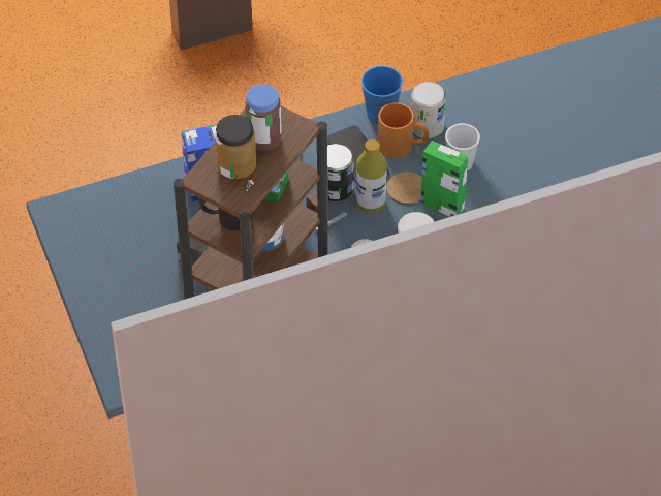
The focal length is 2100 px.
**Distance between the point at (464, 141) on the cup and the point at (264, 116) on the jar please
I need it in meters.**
0.74 metres

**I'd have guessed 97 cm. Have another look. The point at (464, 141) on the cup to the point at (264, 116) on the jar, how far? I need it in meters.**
0.74 metres

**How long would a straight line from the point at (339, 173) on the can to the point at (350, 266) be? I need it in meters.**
0.76 metres

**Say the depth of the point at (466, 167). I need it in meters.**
4.36 metres

